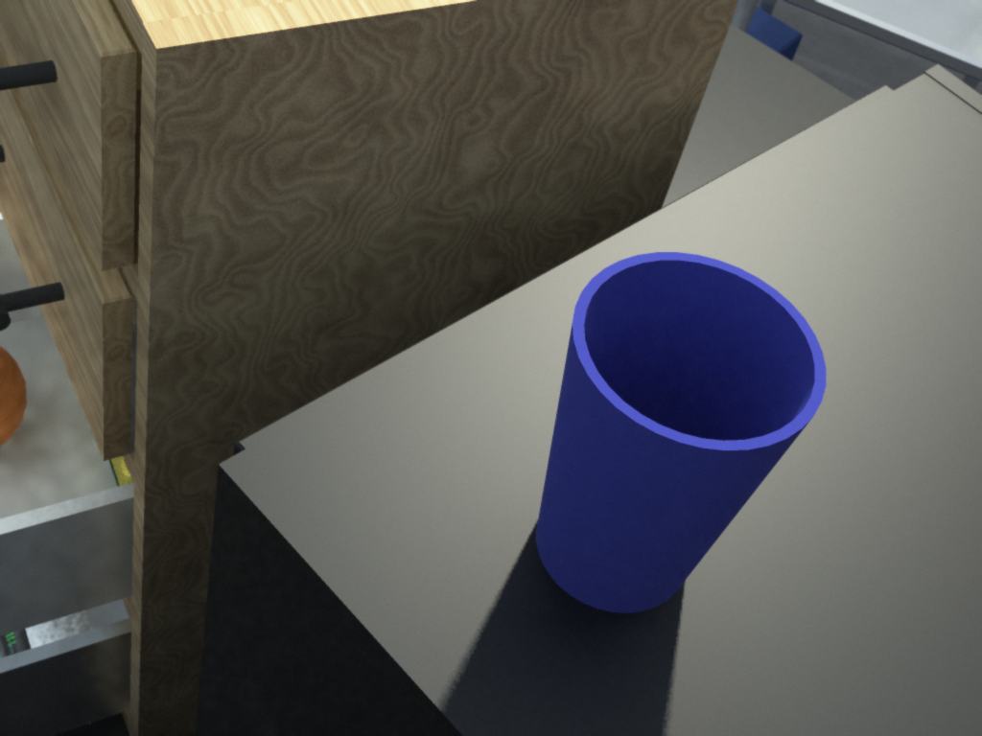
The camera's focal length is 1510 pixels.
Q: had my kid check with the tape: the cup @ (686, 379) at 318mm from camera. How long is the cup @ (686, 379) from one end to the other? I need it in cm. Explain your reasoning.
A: Depth = 31.8 cm (from the question)
Edge pixels: (539, 555), (757, 277)
Size in the image = sqrt((757 - 539)^2 + (555 - 277)^2) = 353 px
Actual size = depth * size in the image / focal length = 31.8 * 353 / 1510 = 7.4 cm
